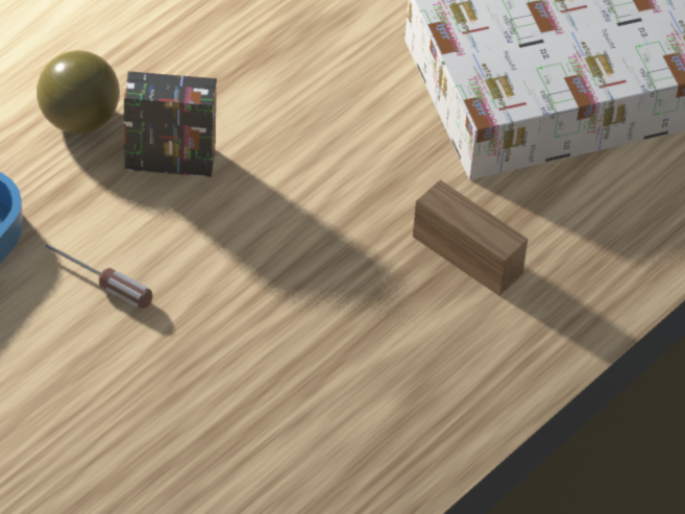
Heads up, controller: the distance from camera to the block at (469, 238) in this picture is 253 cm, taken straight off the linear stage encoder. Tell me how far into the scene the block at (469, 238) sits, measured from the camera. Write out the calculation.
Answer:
Distance ≈ 253.0 cm (your figure)
Answer: 253.0 cm
